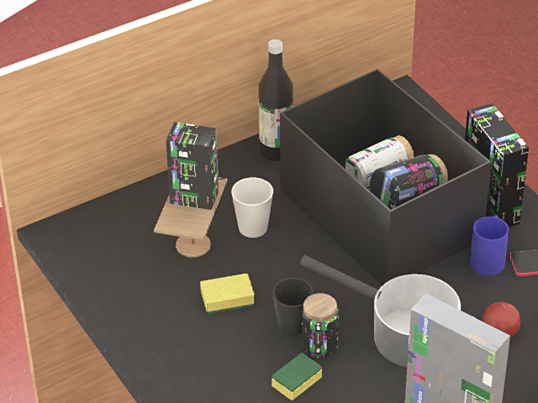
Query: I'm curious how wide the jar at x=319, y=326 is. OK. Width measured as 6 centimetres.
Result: 6 centimetres.
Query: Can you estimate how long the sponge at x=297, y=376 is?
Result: Around 8 centimetres.
